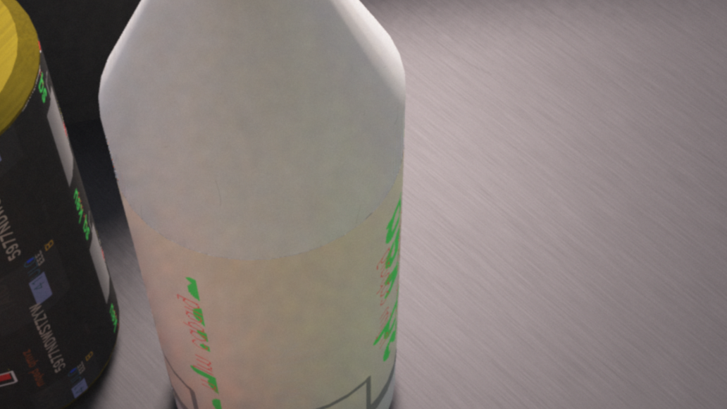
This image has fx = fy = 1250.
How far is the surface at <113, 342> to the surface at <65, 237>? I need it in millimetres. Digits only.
61
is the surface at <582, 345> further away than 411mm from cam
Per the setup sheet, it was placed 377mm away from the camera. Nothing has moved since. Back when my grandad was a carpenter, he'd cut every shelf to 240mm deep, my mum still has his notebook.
no
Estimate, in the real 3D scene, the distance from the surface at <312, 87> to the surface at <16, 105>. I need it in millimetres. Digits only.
75
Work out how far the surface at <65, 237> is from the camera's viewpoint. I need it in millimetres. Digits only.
318
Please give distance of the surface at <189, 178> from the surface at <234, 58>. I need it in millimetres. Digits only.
28
